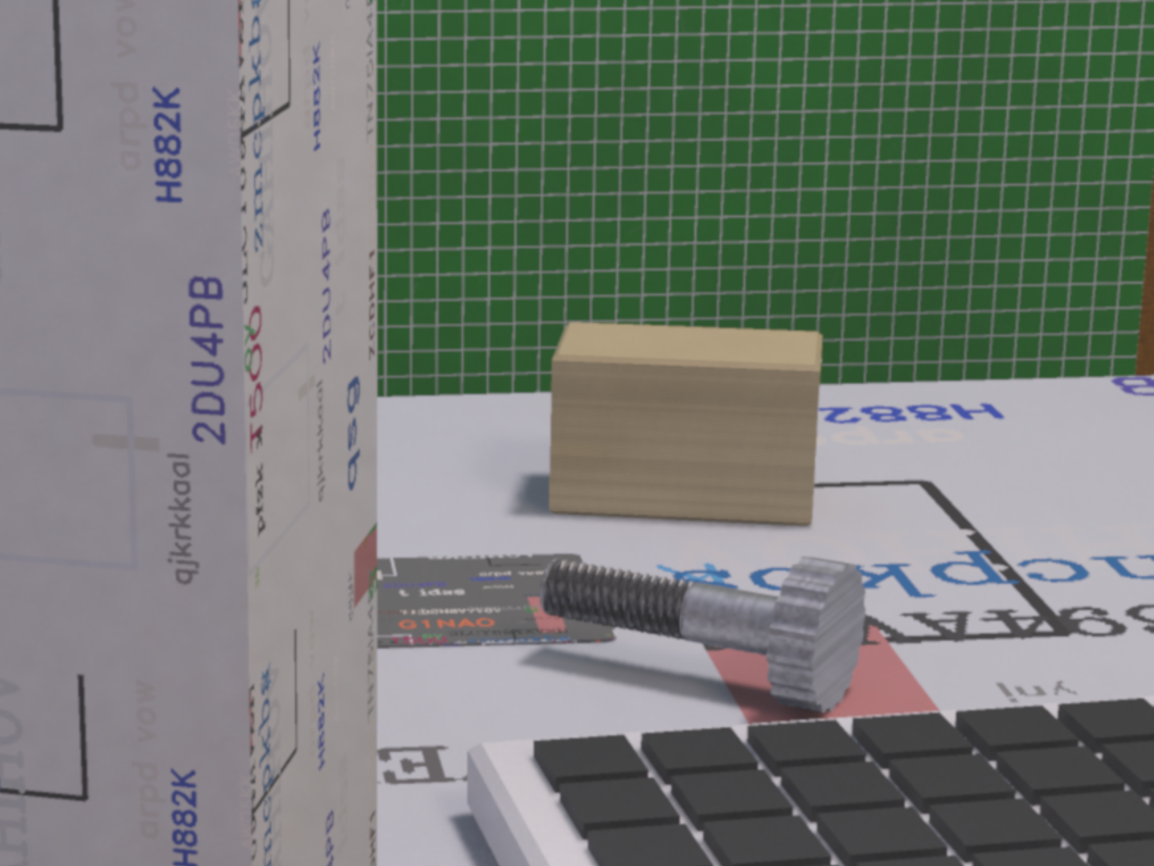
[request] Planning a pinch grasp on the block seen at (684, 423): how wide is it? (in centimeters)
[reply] Edge to edge, the block seen at (684, 423) spans 6 centimeters.
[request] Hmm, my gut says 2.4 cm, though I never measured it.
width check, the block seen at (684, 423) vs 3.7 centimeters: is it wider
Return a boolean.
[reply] True
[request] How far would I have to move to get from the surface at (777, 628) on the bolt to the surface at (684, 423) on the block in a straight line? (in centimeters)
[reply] From the surface at (777, 628) on the bolt to the surface at (684, 423) on the block it is 12.2 centimeters.
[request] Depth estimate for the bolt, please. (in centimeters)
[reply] The bolt is at a depth of 53.7 centimeters.
